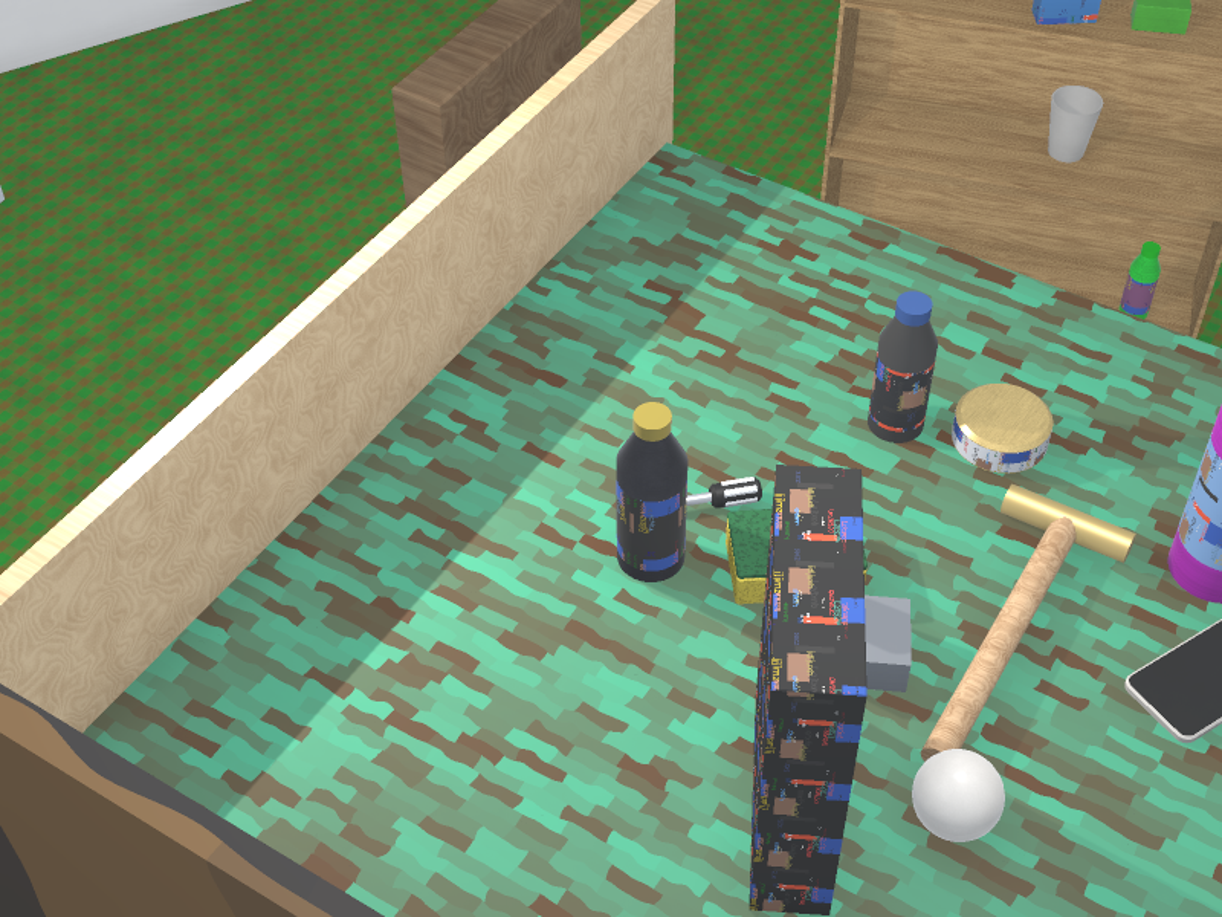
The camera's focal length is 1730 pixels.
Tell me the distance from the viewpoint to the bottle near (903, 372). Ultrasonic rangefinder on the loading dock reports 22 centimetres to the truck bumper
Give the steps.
True size: about 5.0 cm
Opposite edges: (875, 363), (933, 371)
Apparent size = sqrt((933 - 875)^2 + (371 - 363)^2) = 59 px
Depth = focal length * true size / apparent size = 1730 * 5.0 / 59 = 146.6 cm
